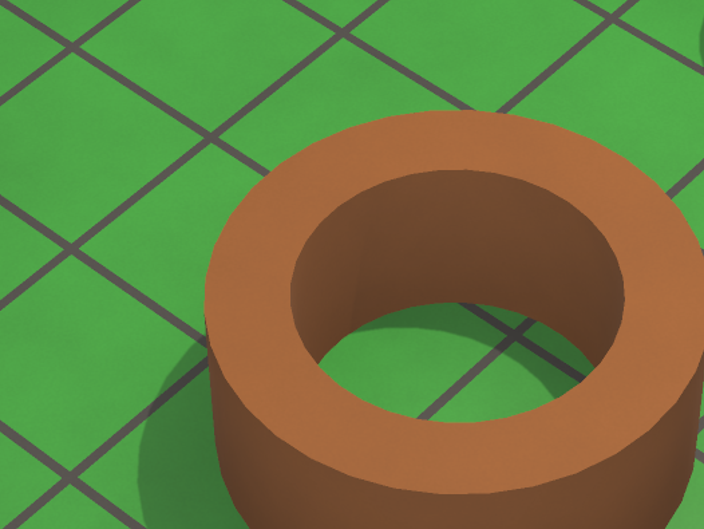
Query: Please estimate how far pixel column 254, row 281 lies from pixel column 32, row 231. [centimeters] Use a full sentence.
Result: Between pixel column 254, row 281 and pixel column 32, row 231, the distance is 9.7 centimetres.
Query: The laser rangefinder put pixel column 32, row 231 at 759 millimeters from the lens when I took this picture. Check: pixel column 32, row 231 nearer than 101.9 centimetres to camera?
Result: Yes
